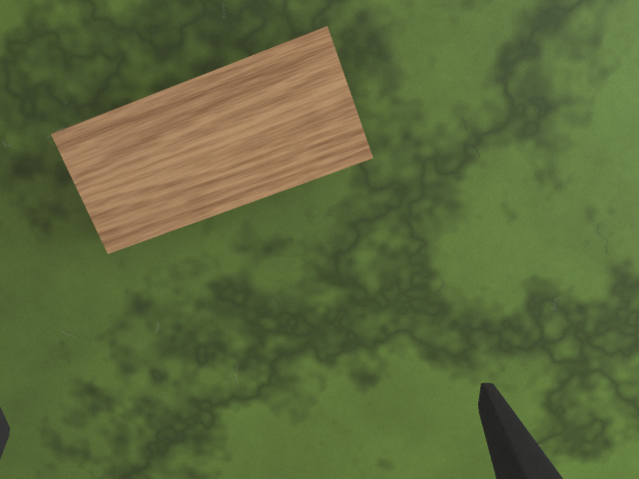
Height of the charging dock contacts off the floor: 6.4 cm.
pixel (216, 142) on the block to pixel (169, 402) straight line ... 13.7 cm.
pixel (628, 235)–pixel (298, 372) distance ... 16 cm.
